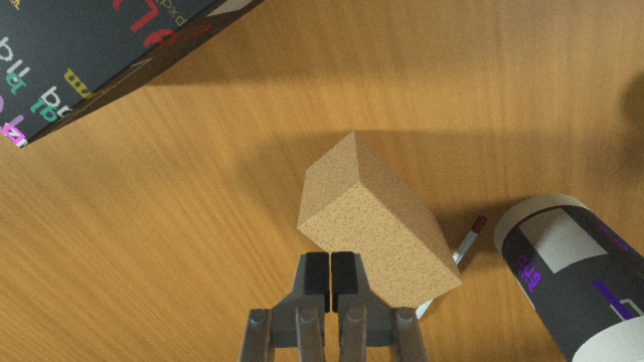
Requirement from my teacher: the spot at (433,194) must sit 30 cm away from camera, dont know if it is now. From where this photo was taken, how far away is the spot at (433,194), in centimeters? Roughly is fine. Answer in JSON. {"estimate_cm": 24}
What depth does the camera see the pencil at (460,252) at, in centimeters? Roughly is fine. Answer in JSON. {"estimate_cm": 26}
